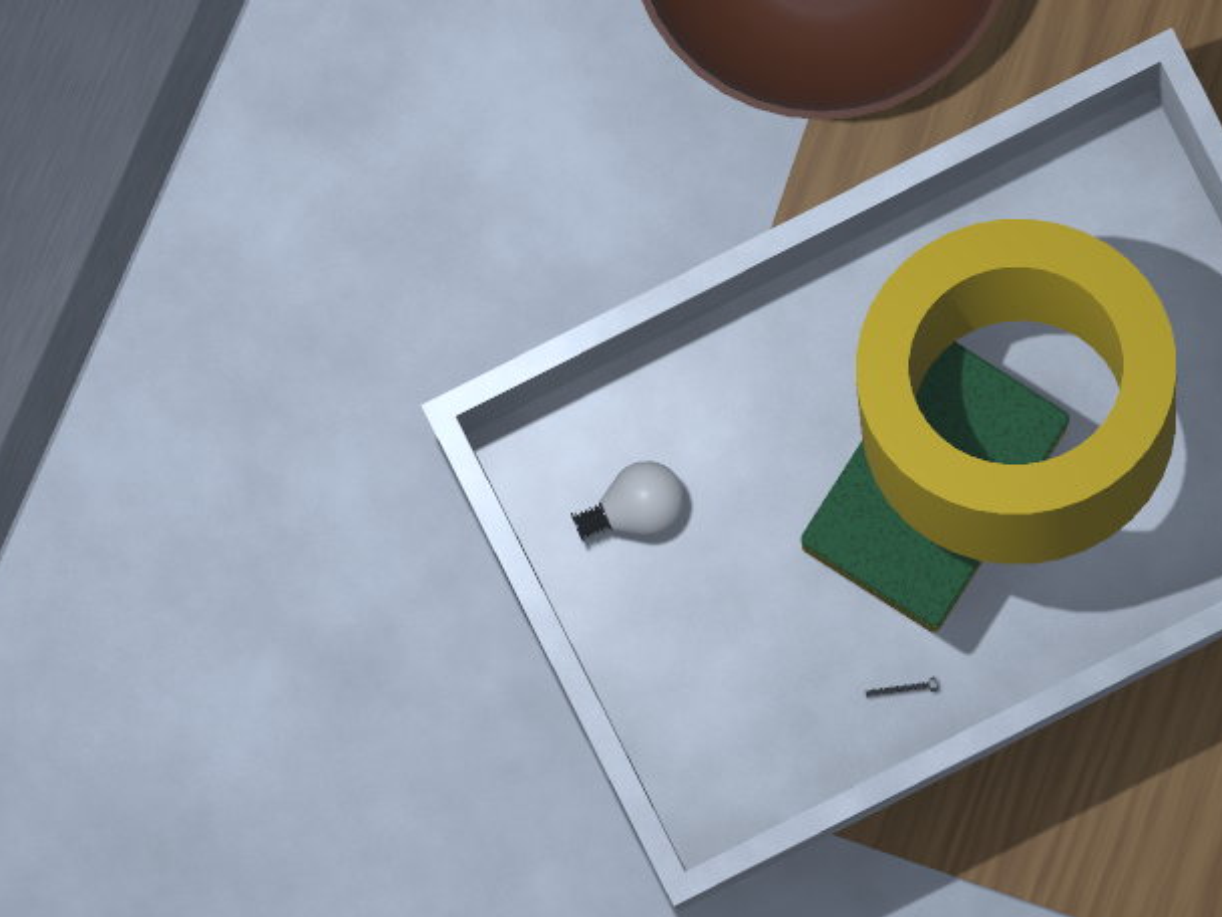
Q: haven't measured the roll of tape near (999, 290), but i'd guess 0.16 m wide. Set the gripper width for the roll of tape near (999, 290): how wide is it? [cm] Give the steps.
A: Distance ≈ 259.2 cm
Edge pixels: (857, 392), (1174, 392)
Size in pixels = 1174 - 857 = 317 px
Focal length ≈ 7350 px
True size = distance * size in pixels / focal length = 259.2 * 317 / 7350 = 11.2 cm
